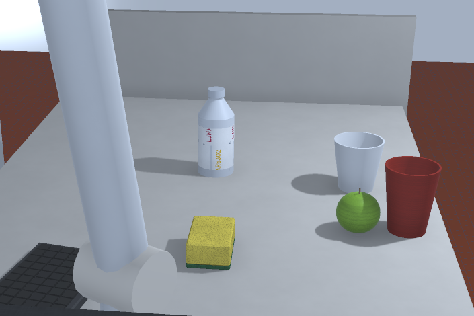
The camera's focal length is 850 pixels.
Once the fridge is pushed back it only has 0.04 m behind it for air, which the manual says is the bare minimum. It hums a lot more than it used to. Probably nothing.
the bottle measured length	0.16 m.
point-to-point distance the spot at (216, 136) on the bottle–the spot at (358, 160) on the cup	0.25 m.
